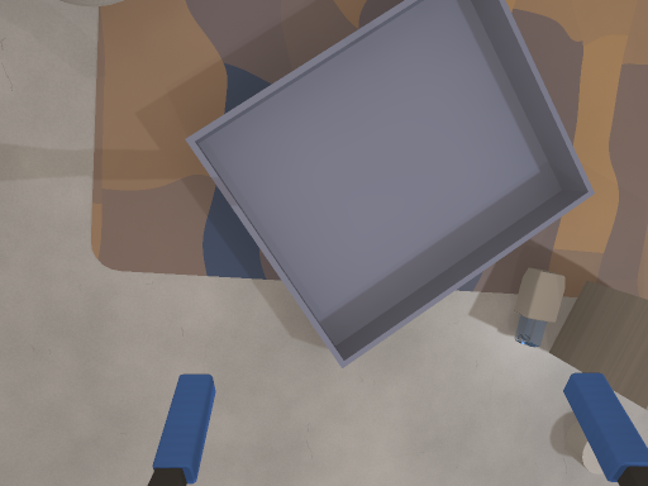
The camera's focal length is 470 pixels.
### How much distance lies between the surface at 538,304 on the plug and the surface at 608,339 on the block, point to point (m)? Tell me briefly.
Estimated: 0.036 m.

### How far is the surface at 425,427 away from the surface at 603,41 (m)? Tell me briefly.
About 0.224 m, straight-line.

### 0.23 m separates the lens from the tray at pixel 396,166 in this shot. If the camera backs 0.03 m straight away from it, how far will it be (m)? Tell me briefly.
That comes to 0.26 m.

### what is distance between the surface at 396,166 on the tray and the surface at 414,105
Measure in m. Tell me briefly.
0.03 m

